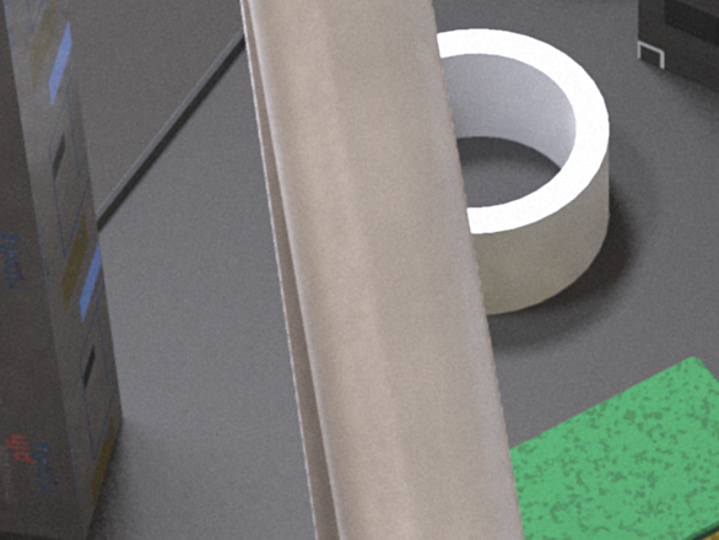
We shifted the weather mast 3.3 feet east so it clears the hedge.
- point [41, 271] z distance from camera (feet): 5.4
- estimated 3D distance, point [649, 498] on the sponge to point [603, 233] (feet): 0.5
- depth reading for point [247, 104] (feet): 6.2
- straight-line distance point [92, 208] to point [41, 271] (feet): 0.2
